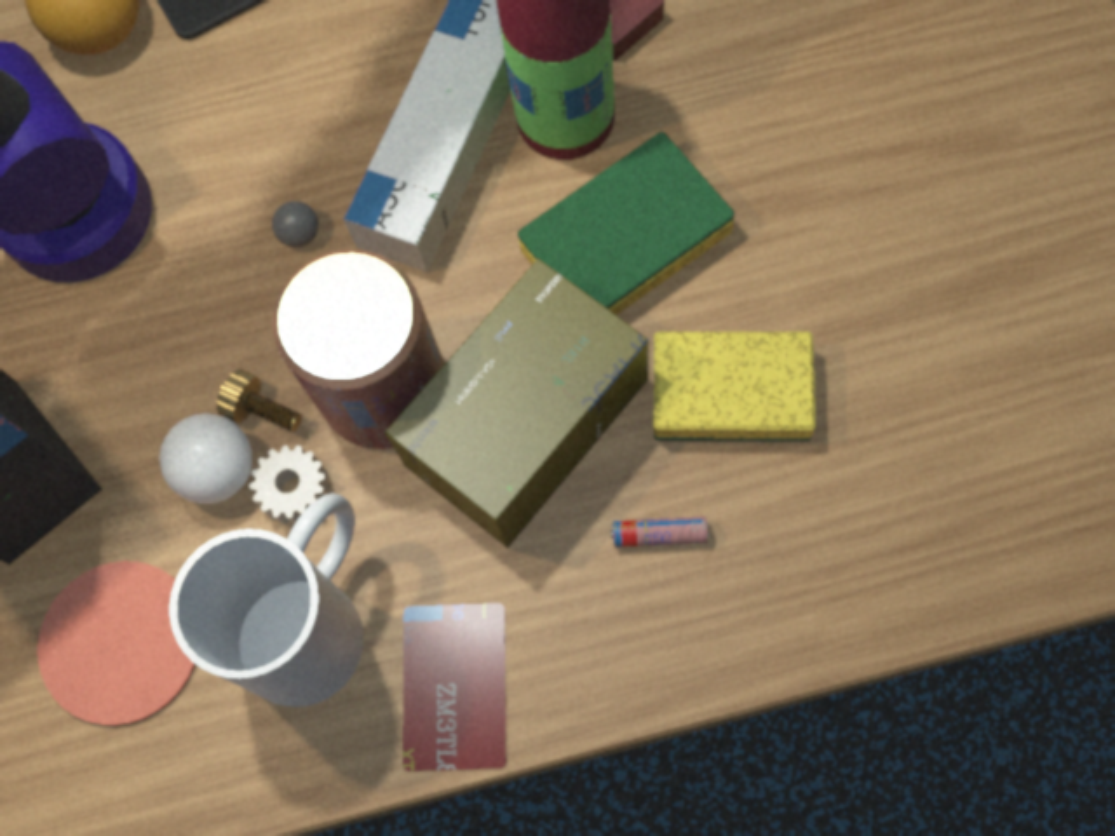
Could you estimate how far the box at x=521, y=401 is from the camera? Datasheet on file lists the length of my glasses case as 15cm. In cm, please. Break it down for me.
Actual span ≈ 12.9 cm
Edges: (442, 495), (601, 305)
Span in the image = √((601 − 442)² + (495 − 305)²) = 248 px
Focal length ≈ 1440 px
Depth = focal length × actual span / span in the image = 1440 × 12.9 / 248 = 74.9 cm
